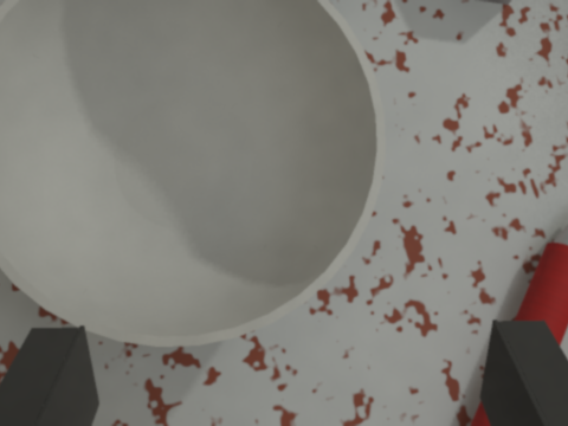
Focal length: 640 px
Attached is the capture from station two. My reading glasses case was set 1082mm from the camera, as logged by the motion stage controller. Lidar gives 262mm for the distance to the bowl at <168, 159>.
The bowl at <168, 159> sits 262mm from the camera.
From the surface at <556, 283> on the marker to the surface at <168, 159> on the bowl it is 167mm.
